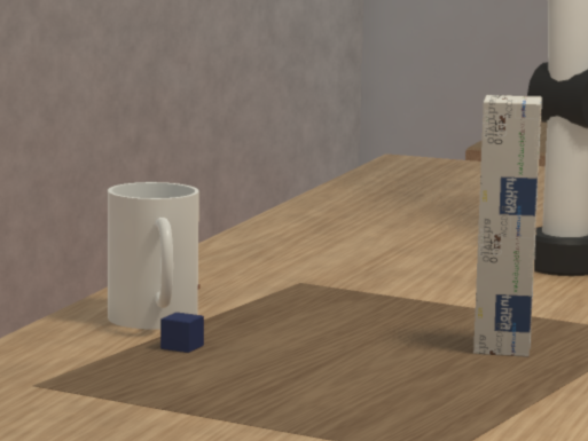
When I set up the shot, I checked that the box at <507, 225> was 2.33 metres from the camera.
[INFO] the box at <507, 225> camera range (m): 2.33
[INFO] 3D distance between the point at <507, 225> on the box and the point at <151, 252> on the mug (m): 0.4
